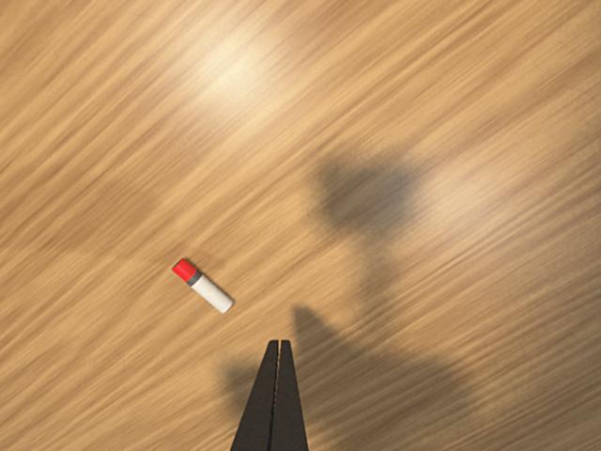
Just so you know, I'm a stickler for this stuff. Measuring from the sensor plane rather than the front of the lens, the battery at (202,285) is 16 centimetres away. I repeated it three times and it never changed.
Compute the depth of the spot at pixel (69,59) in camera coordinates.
approx. 13.1 centimetres
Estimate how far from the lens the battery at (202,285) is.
16 centimetres
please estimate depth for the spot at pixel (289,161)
approx. 15 centimetres
